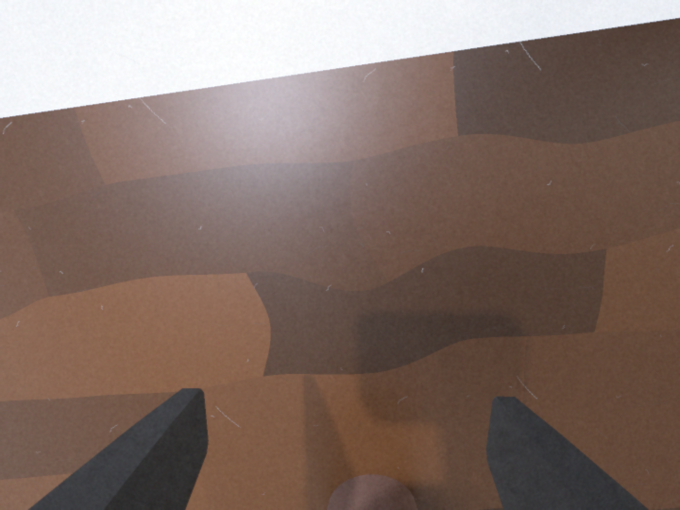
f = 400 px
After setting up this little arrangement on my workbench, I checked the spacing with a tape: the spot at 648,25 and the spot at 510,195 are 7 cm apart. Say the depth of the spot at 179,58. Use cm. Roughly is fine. 14 cm
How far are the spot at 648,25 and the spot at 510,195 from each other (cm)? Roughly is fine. 7 cm
